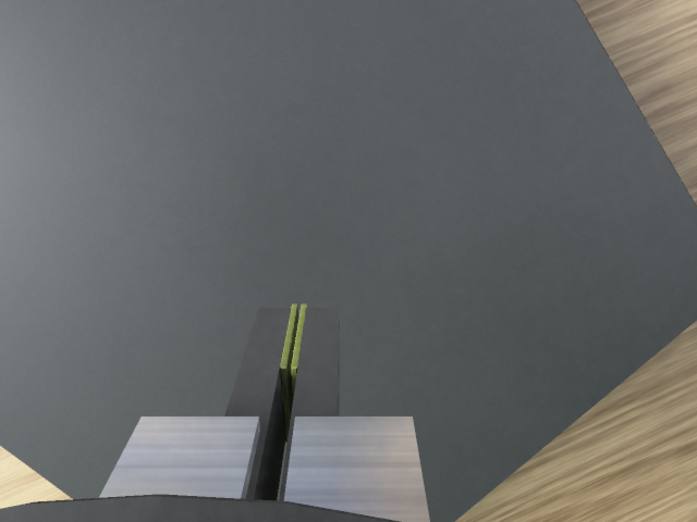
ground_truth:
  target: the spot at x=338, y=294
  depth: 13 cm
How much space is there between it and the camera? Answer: 13 cm
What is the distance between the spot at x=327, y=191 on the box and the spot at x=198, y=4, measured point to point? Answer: approx. 5.1 cm
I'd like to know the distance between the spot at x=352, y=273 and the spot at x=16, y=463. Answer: approx. 13.2 cm
